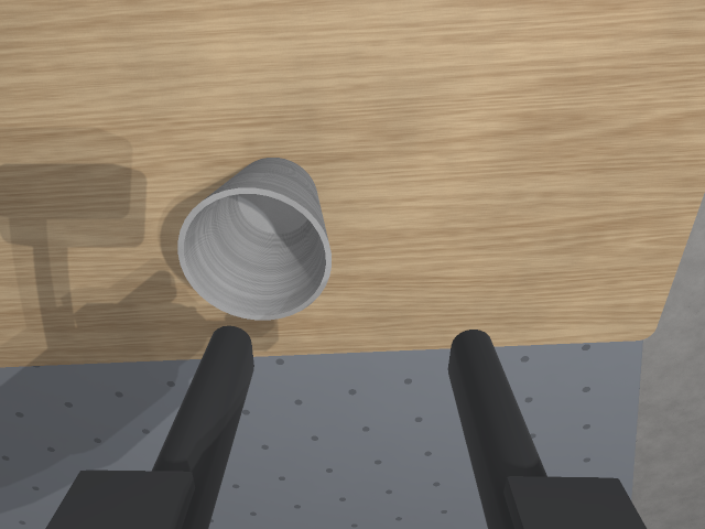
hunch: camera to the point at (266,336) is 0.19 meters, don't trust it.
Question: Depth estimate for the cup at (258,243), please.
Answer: approx. 0.305 meters

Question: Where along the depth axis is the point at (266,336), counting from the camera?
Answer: approx. 0.368 meters

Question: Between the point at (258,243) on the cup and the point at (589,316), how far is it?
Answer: approx. 0.253 meters

